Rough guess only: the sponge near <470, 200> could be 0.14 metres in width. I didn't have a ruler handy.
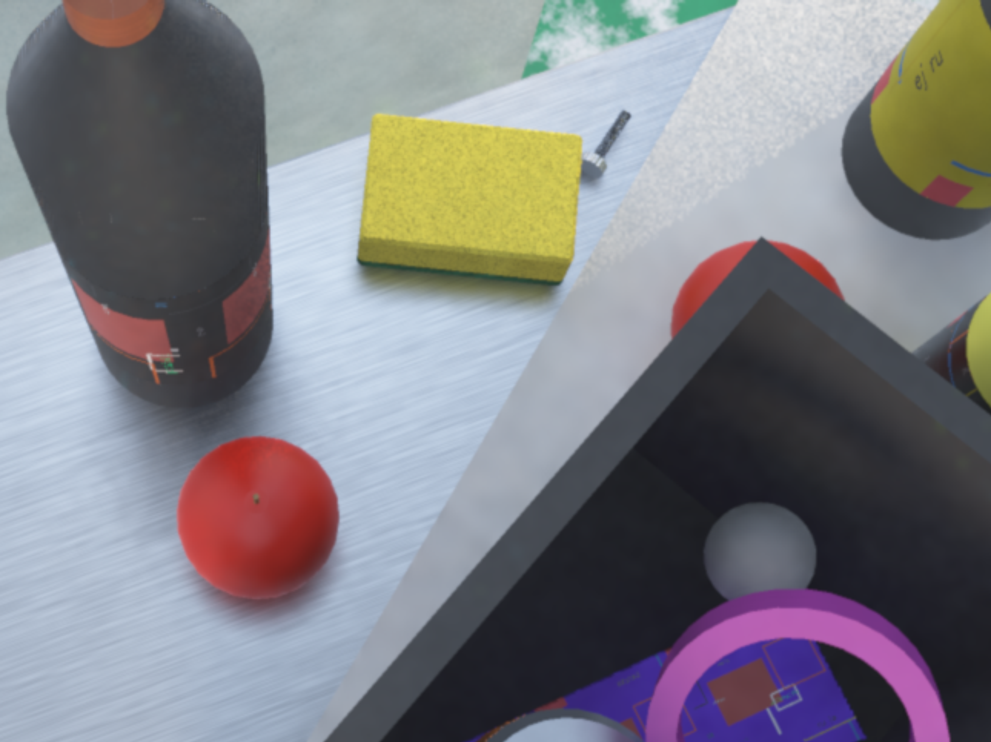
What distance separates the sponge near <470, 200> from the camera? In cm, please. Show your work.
Real span ≈ 10.1 cm
Edges: (365, 189), (576, 211)
Apparent span = sqrt((576 - 365)^2 + (211 - 189)^2) = 212 px
Focal length ≈ 1520 px
Distance = focal length * real span / apparent span = 1520 * 10.1 / 212 = 72.4 cm
